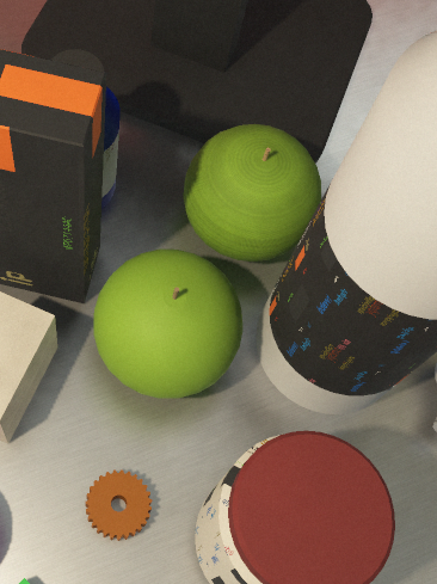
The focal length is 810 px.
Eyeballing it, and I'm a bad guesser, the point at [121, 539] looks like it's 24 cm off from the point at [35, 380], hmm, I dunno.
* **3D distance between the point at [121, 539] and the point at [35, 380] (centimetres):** 9.8
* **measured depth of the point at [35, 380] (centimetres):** 44.8
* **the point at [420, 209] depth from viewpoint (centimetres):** 28.2
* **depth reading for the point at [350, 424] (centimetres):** 48.3
